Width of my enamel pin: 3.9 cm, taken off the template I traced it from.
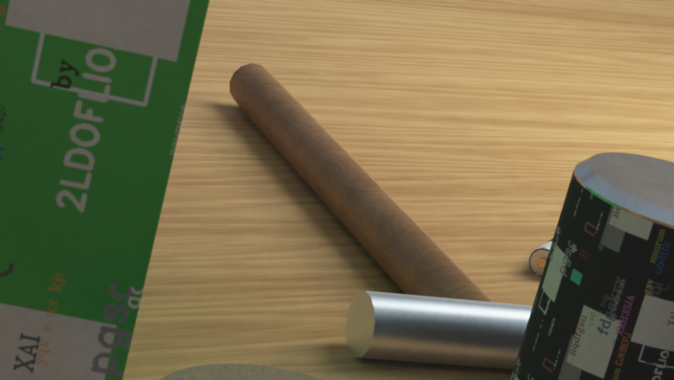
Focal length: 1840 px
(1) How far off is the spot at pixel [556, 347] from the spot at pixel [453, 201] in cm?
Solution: 29.9 cm
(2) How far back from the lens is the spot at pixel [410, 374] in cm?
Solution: 72.7 cm
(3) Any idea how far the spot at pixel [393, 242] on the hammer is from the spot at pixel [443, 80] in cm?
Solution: 39.8 cm
